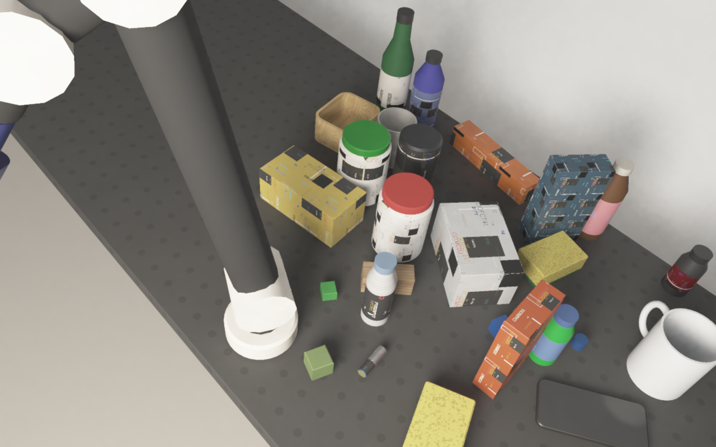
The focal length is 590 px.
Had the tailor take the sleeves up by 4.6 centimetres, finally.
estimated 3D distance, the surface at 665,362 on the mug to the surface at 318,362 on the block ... 46.4 centimetres.
